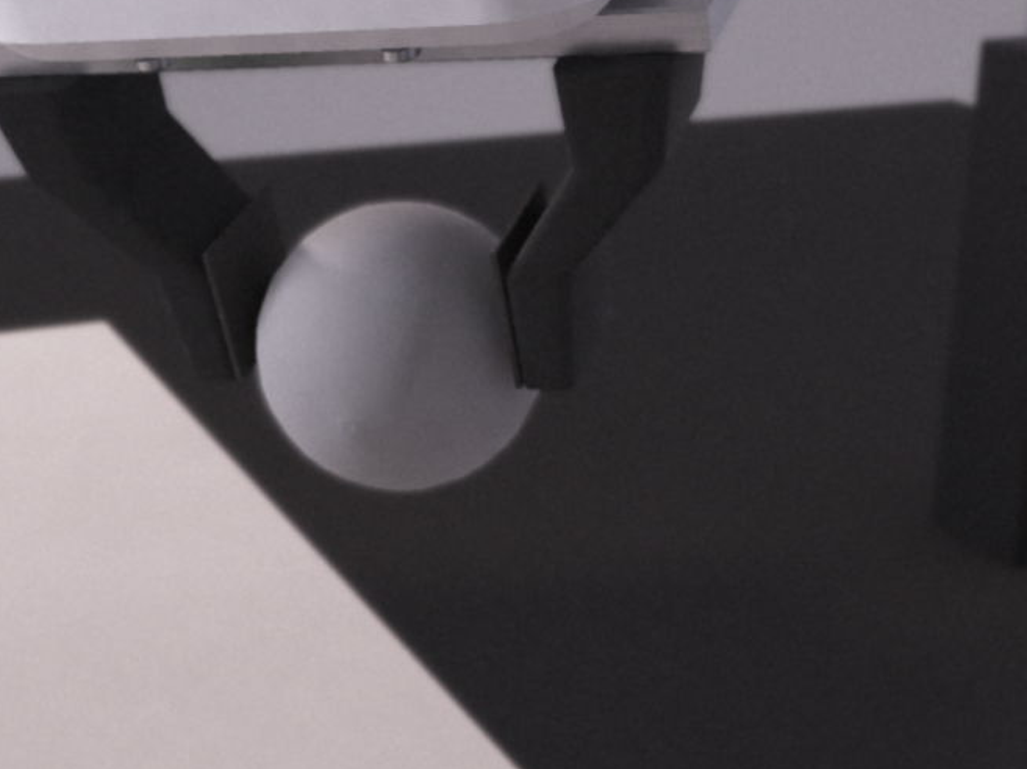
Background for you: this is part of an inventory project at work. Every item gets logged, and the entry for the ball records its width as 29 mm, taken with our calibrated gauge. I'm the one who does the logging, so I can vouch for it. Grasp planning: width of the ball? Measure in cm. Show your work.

Physical span = 2.9 cm (from the question)
No estimate is needed, so the answer is 2.9 cm.
